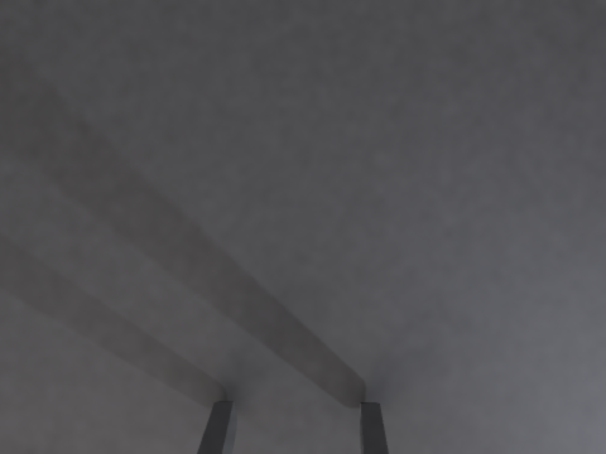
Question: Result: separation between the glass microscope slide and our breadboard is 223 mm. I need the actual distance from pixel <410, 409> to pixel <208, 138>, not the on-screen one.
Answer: I get 94 mm.

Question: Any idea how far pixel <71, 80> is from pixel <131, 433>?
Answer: It's about 105 mm.

